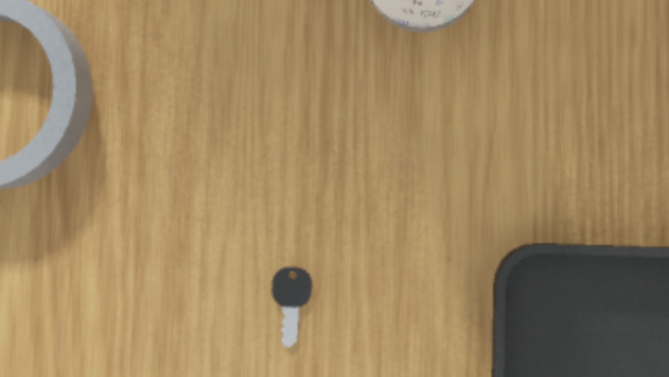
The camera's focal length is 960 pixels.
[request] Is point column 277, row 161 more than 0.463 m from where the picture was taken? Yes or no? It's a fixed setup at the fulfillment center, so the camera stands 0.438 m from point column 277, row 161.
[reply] No
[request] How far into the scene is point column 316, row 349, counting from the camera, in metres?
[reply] 0.435 m
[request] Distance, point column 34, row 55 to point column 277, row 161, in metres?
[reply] 0.126 m
